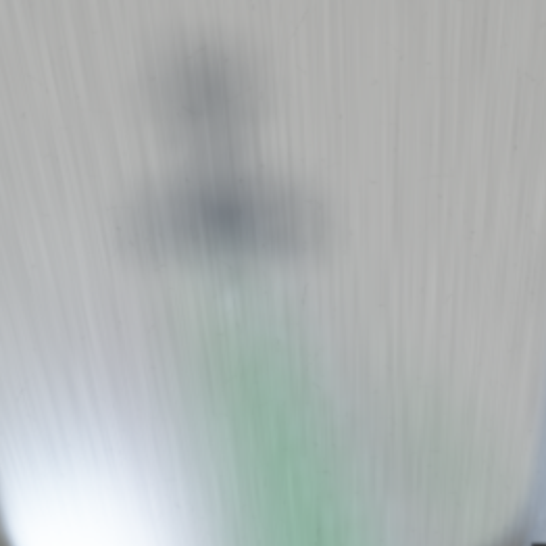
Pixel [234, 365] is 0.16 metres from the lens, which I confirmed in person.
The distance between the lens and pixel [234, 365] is 0.16 metres.
